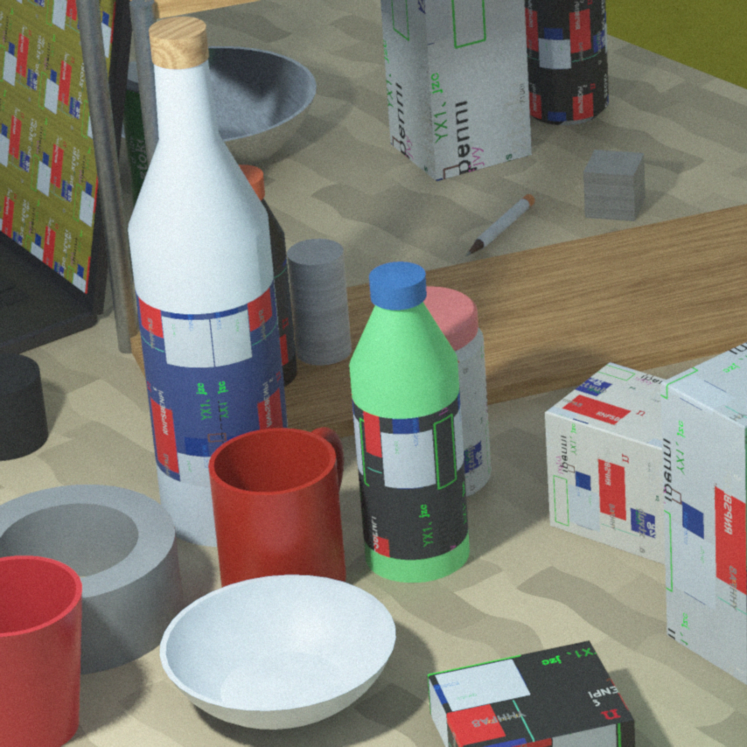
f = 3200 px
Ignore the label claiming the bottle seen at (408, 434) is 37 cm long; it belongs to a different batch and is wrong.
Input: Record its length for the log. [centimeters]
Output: 18 cm
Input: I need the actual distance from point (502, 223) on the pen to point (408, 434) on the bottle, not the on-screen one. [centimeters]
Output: 42 cm
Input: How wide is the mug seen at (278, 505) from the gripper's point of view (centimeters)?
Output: 7 cm
